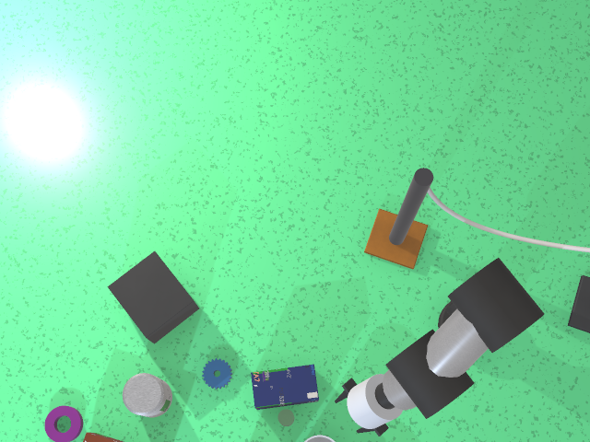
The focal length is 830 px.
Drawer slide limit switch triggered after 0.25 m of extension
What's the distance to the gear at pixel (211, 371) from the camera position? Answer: 1.58 m.
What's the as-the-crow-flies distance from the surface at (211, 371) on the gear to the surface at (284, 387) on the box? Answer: 0.16 m.
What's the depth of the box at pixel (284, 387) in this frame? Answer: 1.51 m.
